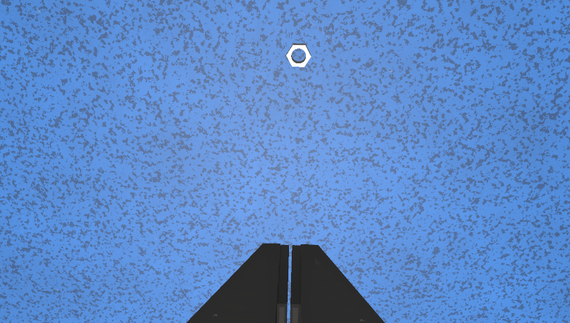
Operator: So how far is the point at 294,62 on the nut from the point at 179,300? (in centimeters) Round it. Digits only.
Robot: 16
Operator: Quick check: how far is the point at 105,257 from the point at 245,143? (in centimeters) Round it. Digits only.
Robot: 11
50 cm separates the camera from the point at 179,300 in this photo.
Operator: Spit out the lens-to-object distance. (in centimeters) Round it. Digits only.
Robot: 50
